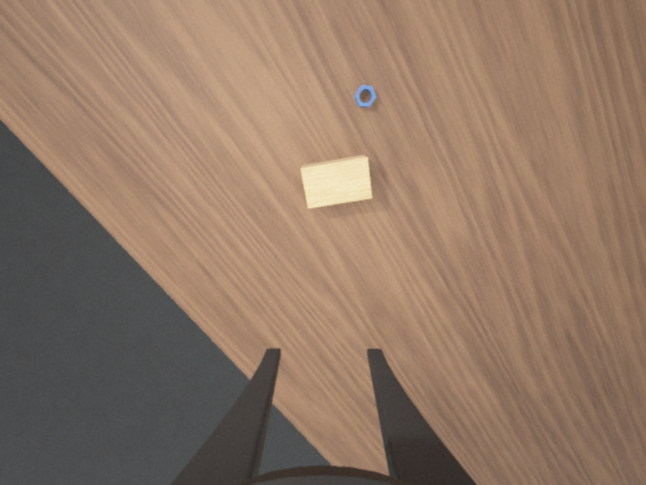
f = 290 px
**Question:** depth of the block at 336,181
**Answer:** 20.5 centimeters

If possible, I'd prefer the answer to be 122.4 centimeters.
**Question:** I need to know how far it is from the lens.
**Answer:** 20.5 centimeters

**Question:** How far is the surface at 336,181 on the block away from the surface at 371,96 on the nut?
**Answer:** 6.3 centimeters

